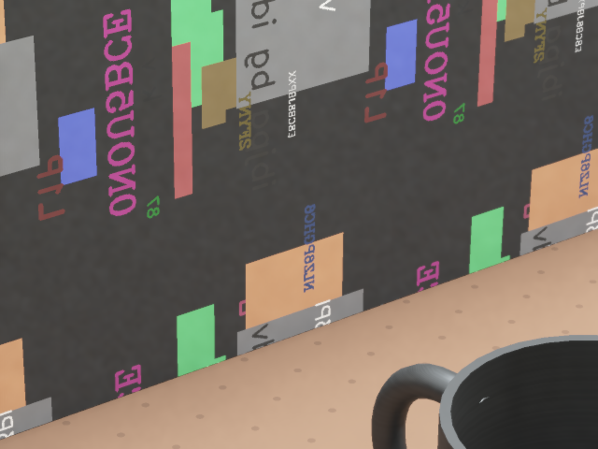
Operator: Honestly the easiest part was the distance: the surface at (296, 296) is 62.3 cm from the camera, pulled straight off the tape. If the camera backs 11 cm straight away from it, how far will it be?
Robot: 73.3 cm
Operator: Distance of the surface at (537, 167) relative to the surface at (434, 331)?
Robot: around 6.2 cm
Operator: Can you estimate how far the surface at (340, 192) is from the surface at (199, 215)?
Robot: around 4.6 cm
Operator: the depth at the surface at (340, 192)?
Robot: around 61.8 cm
